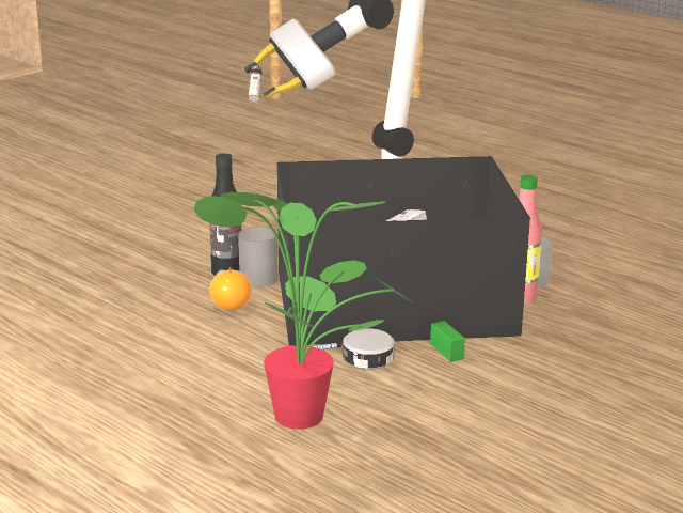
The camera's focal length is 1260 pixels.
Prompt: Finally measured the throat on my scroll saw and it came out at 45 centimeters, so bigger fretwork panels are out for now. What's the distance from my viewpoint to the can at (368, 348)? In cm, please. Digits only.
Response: 204

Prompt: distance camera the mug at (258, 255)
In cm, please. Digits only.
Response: 230

